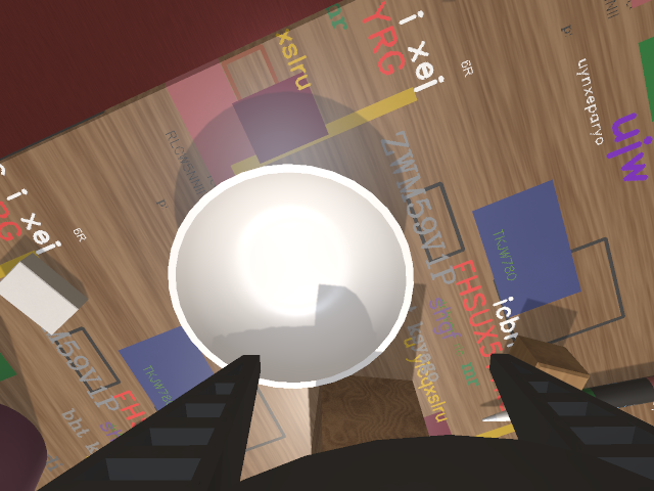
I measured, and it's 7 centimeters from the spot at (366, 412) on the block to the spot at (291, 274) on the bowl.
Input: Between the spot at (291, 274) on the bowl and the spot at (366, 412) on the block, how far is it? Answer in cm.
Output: 7 centimeters
